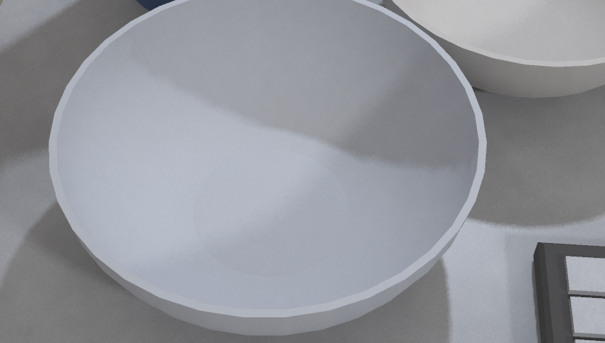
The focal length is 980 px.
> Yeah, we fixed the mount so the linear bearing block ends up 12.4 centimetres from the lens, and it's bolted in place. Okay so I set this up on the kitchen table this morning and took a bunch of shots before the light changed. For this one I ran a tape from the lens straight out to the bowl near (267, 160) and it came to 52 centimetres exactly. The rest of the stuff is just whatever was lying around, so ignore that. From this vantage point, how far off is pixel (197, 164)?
51.6 centimetres.
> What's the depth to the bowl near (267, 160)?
52 centimetres.
